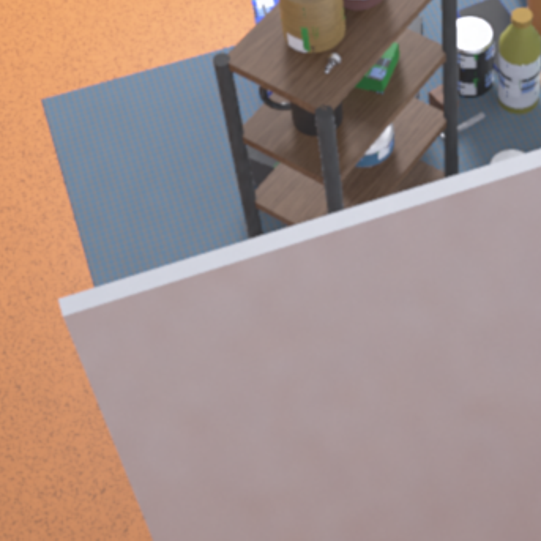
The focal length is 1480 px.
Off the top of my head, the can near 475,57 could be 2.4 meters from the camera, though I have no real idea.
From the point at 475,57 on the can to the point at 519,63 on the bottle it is 0.07 meters.
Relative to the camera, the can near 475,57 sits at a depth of 2.21 meters.
